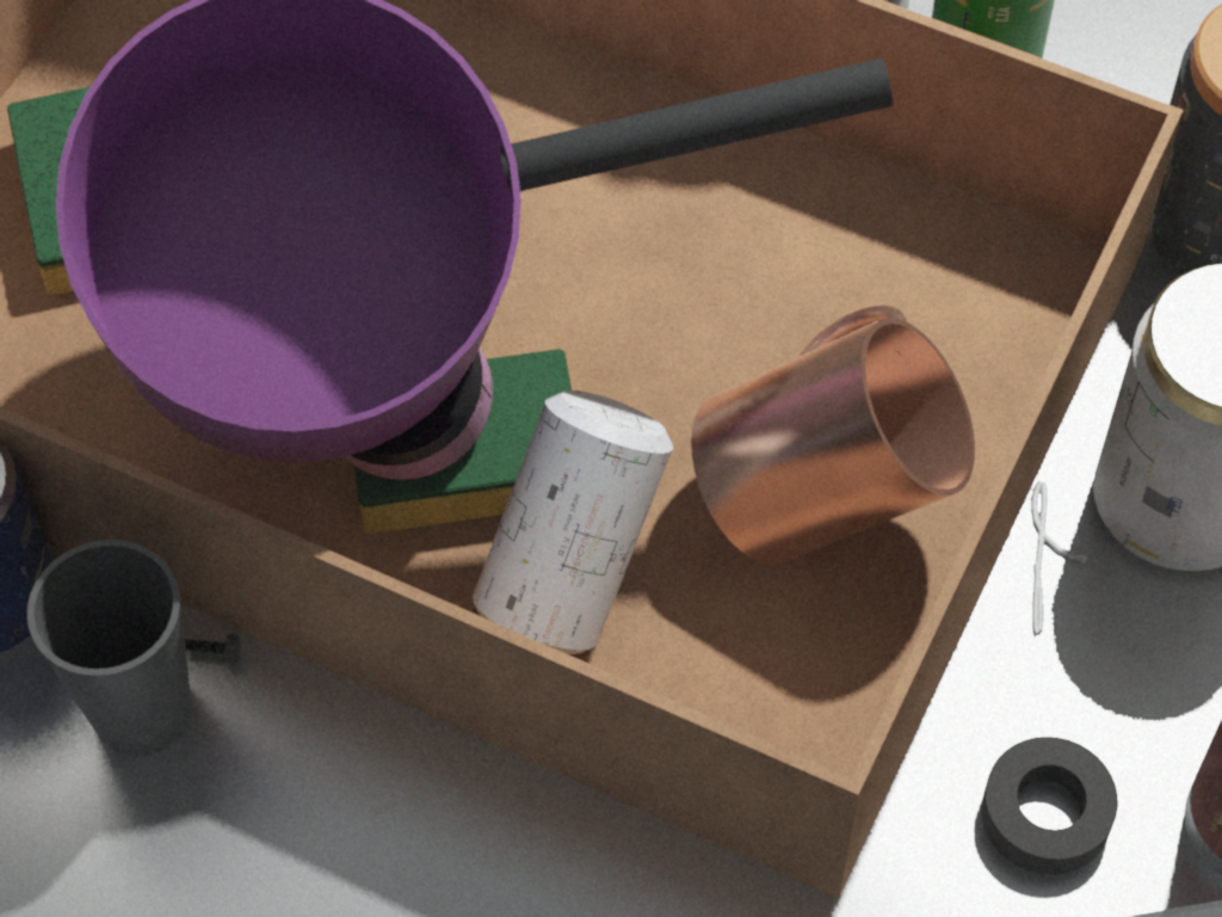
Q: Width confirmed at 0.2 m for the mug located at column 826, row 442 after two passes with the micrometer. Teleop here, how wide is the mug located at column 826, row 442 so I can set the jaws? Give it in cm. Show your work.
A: Real span = 20.0 cm, as given
There's nothing to calculate: the width is 20.0 cm.
